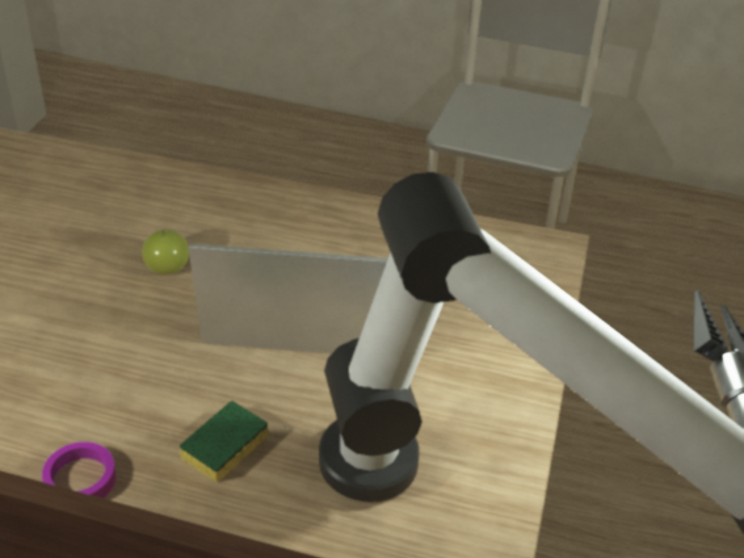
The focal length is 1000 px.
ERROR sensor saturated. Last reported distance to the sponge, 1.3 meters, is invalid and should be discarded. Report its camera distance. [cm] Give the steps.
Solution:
Real size: about 11.4 cm
Endpoints: (195, 466), (252, 414)
Size in pixels = sqrt((252 - 195)^2 + (466 - 414)^2) = 77 px
Depth = focal length * real size / size in pixels = 1000 * 11.4 / 77 = 148.1 cm
